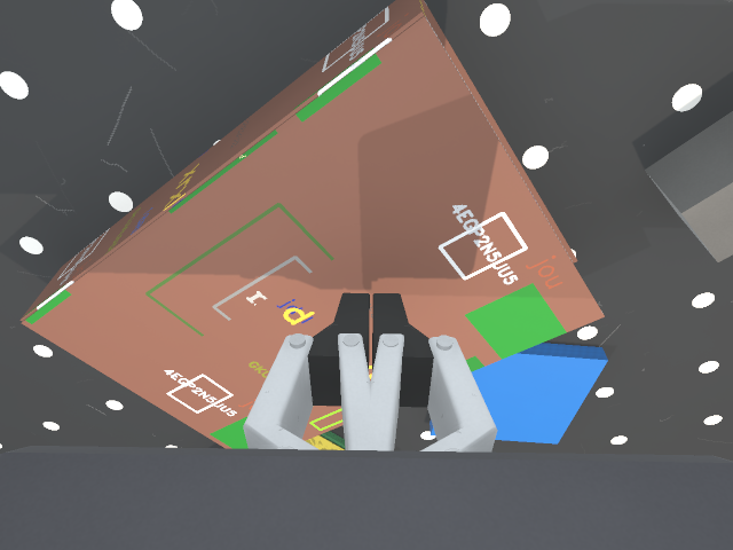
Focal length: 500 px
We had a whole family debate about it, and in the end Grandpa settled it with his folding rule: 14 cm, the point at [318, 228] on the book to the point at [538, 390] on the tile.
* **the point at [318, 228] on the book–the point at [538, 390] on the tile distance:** 14 cm.
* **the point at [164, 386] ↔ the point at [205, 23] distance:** 13 cm.
